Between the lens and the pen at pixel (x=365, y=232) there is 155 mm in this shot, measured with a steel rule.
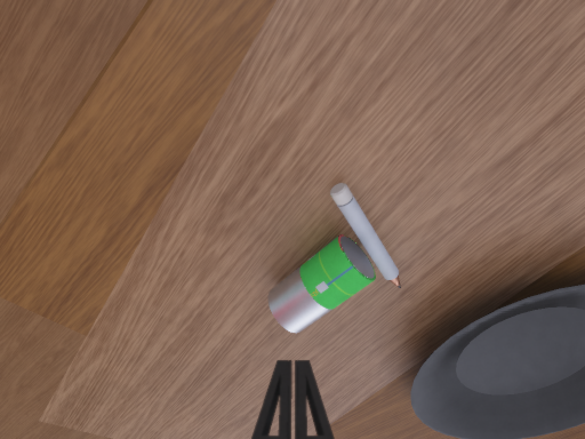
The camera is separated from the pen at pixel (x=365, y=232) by 155 mm.
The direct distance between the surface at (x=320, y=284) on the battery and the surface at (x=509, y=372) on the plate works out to 168 mm.
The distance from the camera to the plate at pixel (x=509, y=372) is 230 mm.
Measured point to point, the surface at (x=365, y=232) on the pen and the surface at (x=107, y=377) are 189 mm apart.
